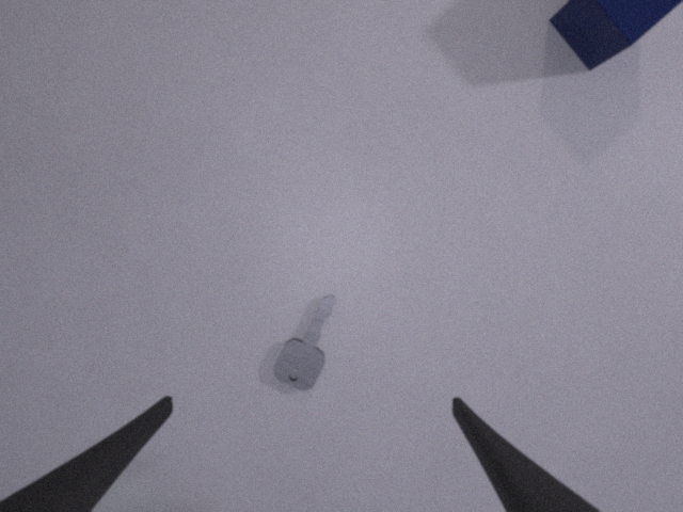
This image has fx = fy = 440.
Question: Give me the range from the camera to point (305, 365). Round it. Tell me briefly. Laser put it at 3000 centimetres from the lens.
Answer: About 21 centimetres, going by the photo. Is 3000 centimetres a typo?

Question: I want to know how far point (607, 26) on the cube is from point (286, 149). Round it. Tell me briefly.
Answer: I'd say 14 centimetres.

